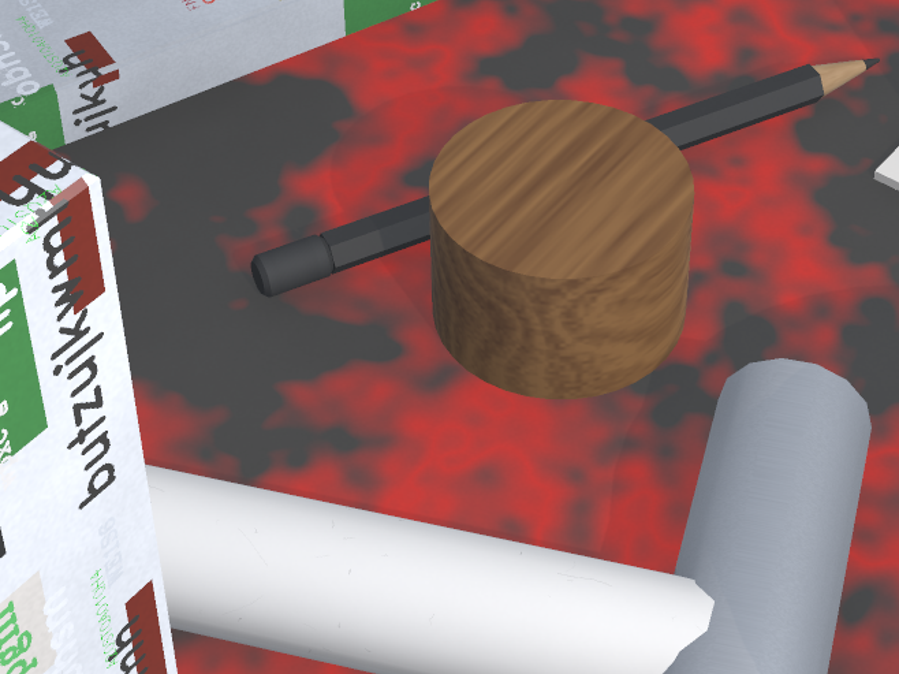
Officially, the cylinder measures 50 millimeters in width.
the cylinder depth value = 419 millimeters
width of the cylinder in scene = 50 millimeters
